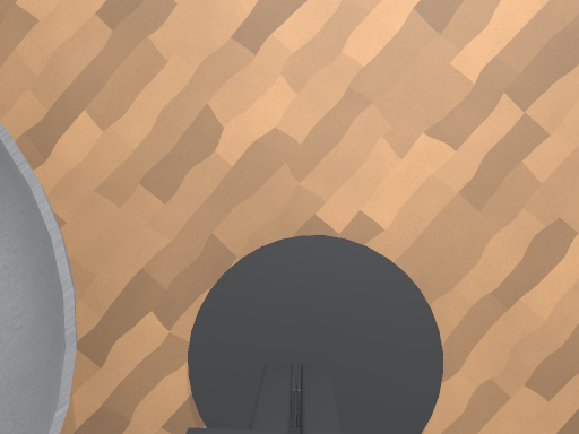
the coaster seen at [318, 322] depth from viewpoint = 5.9 inches.
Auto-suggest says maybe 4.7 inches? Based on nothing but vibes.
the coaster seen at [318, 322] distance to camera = 5.9 inches.
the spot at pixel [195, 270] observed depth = 6 inches.
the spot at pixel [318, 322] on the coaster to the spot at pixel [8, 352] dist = 4.7 inches.
